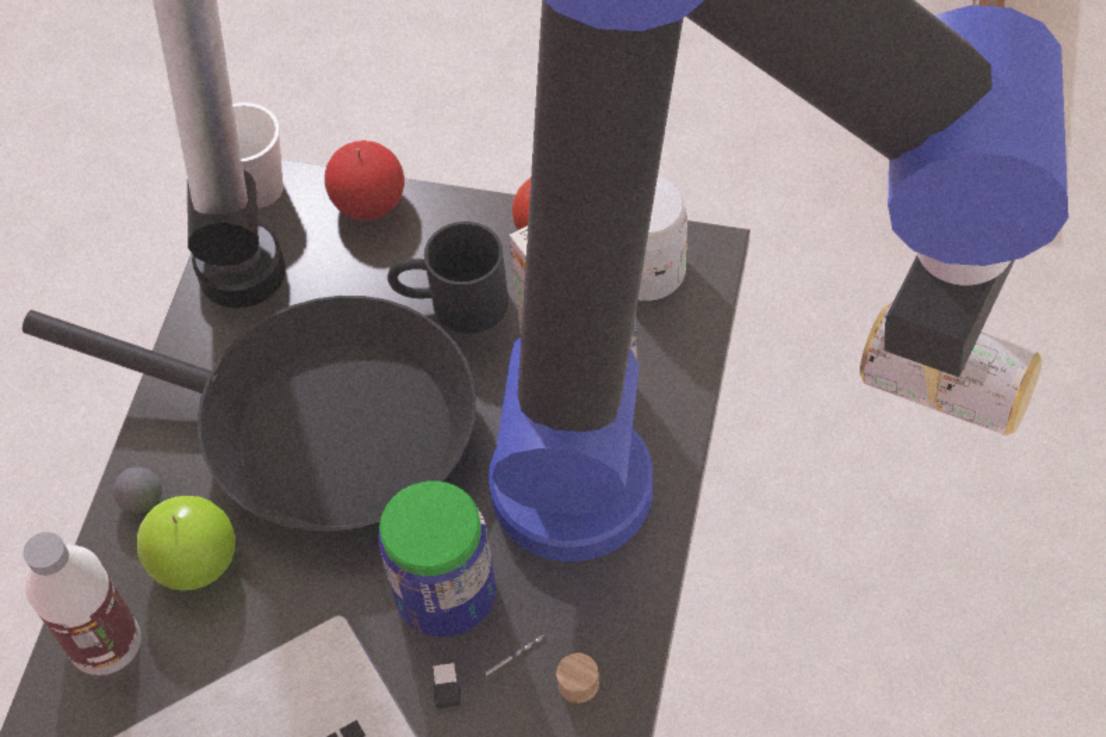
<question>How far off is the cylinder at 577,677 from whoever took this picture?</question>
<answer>1.38 m</answer>
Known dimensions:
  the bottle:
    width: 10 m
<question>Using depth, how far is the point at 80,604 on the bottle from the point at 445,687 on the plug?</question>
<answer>0.29 m</answer>
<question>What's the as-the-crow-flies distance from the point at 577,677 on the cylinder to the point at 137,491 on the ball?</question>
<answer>0.41 m</answer>
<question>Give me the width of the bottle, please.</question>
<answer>That 10 m doesn't fit this picture. I'd estimate 0.06 m.</answer>
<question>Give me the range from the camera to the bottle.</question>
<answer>1.31 m</answer>
